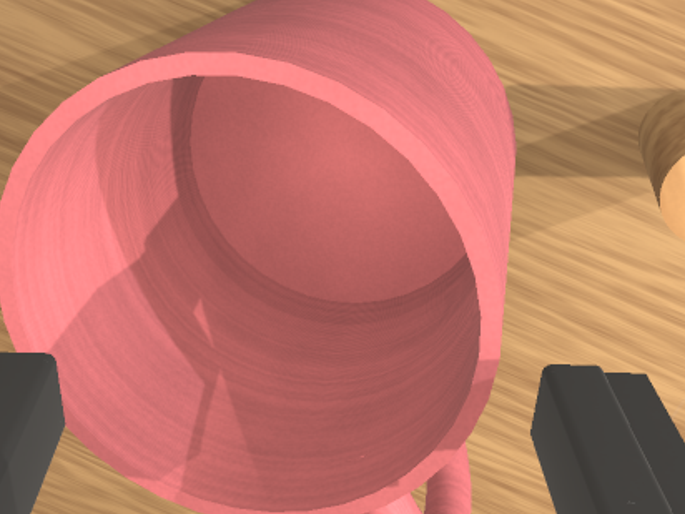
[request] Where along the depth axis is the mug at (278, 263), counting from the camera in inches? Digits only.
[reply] 8.6
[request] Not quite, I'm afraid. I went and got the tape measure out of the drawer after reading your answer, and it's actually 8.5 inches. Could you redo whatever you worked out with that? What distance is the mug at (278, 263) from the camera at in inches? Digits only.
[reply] 8.5
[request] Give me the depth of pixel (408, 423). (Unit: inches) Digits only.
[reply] 6
